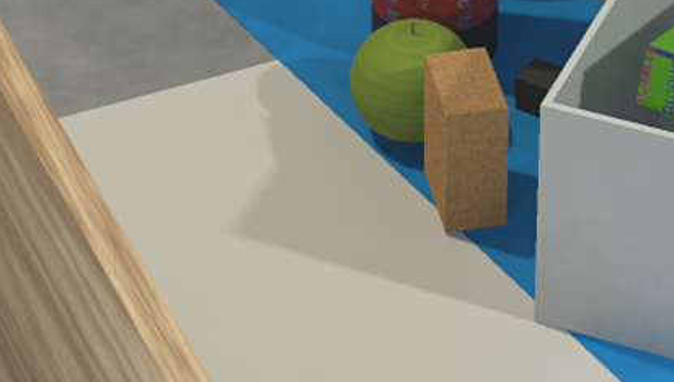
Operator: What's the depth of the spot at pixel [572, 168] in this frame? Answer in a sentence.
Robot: Seen from the camera, the spot at pixel [572, 168] lies at a depth of 1.9 m.
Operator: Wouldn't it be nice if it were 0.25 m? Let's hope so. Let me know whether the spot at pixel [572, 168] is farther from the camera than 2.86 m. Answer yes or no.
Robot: no
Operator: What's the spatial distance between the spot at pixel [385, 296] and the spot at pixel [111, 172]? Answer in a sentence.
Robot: The direct distance between the spot at pixel [385, 296] and the spot at pixel [111, 172] works out to 0.22 m.
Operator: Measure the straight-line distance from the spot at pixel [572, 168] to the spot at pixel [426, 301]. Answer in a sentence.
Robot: Measured in 3D, the distance from the spot at pixel [572, 168] to the spot at pixel [426, 301] is 0.16 m.
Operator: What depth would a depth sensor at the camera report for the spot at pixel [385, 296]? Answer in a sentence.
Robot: The distance from the camera to the spot at pixel [385, 296] is 2.01 m.
